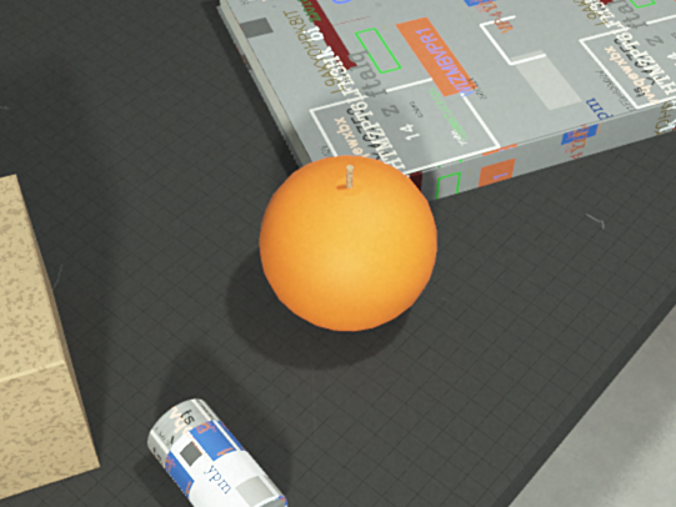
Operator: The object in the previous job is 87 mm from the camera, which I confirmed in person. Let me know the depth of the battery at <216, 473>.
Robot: about 365 mm
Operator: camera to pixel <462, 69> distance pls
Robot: about 509 mm
